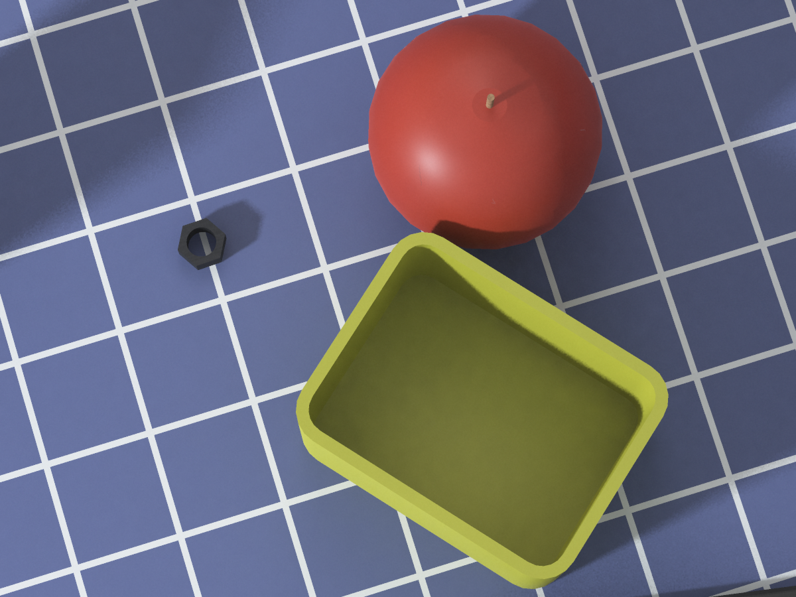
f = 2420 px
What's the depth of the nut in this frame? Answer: 897 mm.
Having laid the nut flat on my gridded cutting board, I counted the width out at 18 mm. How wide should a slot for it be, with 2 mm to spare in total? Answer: 20 mm.
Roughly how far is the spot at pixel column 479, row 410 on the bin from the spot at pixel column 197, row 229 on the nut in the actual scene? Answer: 124 mm.
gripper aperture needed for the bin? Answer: 109 mm.
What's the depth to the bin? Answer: 885 mm.
